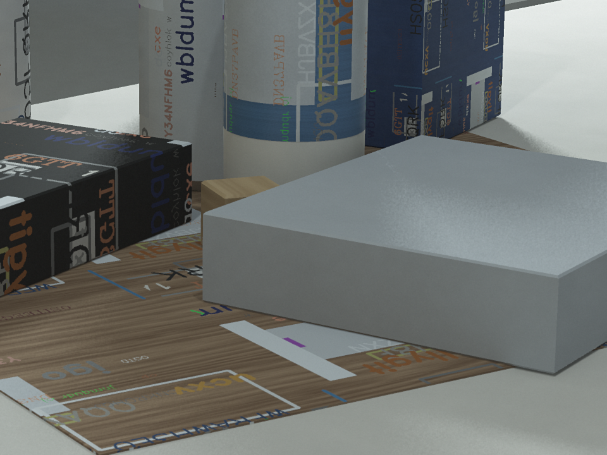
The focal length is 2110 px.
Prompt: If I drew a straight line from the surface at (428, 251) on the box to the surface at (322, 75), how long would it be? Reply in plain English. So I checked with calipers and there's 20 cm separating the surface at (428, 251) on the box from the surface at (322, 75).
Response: 20 cm

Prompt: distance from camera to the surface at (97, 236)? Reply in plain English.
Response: 108.5 cm.

